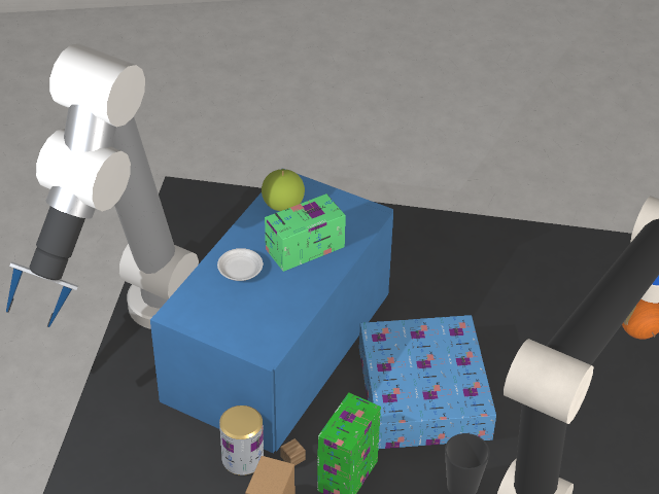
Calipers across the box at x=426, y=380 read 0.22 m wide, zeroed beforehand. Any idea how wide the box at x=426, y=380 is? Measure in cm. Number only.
22

